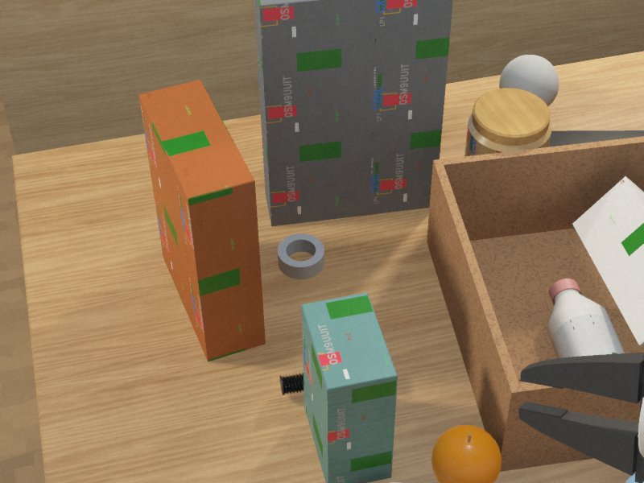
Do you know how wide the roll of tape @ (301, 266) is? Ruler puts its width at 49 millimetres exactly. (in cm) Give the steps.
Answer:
True size ≈ 4.9 cm (from the question)
Answer: 4.9 cm
